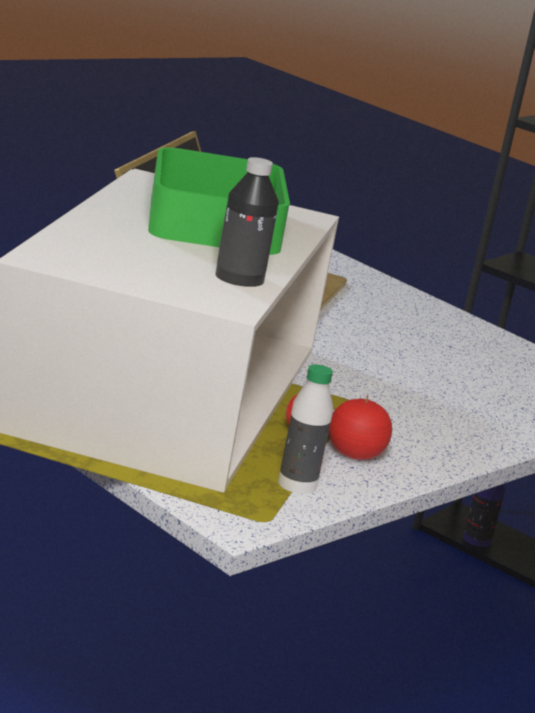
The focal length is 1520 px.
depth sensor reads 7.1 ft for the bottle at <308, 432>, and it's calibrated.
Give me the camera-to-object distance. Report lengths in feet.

7.1 ft

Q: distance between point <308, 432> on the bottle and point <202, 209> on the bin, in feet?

~1.3 ft

